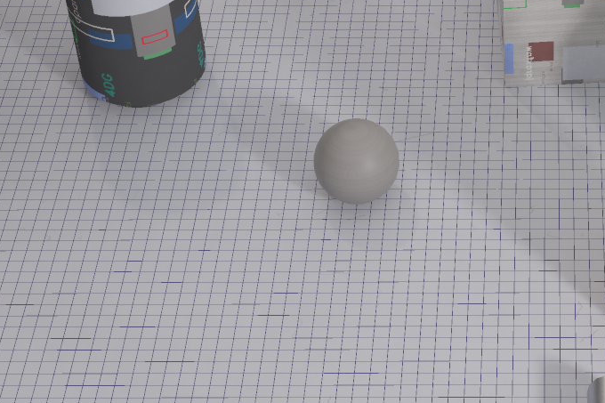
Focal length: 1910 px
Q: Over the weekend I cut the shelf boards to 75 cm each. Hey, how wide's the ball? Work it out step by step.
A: Distance from the camera ≈ 107.1 cm
Endpoints: (313, 161), (399, 161)
Apparent size = 399 - 313 = 86 px
Real size = distance from the camera * apparent size / focal length = 107.1 * 86 / 1910 = 4.8 cm
